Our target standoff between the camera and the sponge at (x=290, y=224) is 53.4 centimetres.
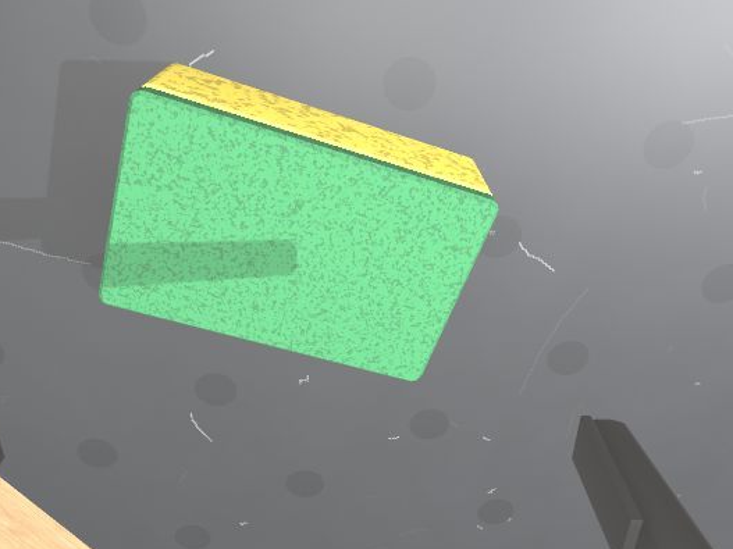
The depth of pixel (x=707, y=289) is 21.2 centimetres.
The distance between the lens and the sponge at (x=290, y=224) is 15.7 centimetres.
